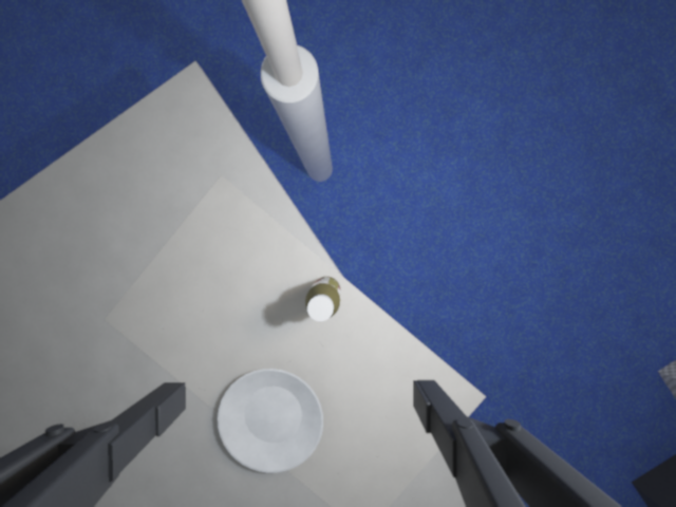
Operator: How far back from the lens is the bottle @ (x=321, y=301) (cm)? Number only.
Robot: 39
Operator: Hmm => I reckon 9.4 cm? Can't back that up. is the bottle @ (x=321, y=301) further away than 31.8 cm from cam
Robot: Yes.
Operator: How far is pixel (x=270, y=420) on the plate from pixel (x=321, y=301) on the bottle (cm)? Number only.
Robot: 28.5
